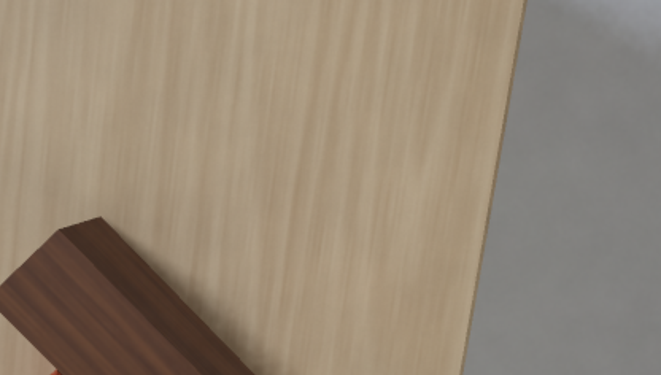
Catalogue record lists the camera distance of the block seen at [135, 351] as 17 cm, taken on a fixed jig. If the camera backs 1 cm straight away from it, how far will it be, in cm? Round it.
Going by the figure you gave, it's 18 cm.

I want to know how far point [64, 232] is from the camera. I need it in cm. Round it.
It's 17 cm away.

